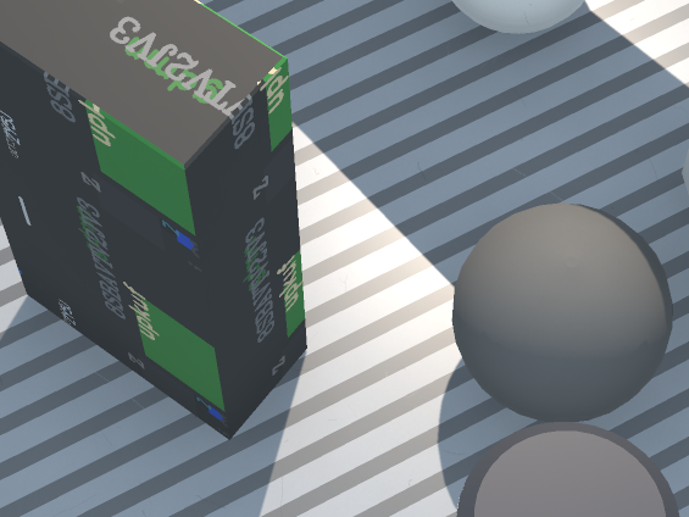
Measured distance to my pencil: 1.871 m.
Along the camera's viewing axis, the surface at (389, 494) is 0.604 m out.
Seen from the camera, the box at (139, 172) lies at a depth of 0.484 m.
